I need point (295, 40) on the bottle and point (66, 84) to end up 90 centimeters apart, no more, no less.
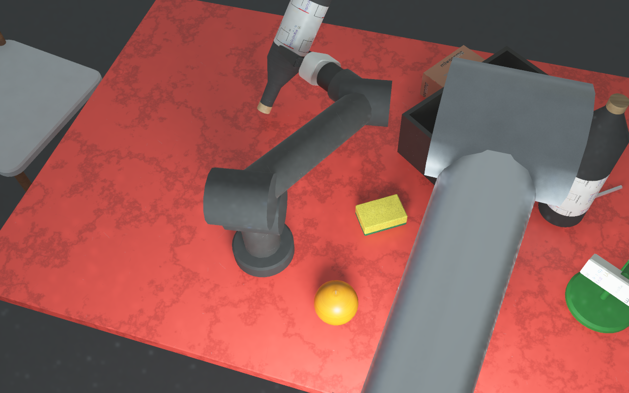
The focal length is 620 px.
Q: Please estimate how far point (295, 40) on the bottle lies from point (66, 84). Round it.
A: I get 99 centimeters.
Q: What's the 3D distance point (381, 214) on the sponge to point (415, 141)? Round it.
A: Somewhere around 17 centimeters.
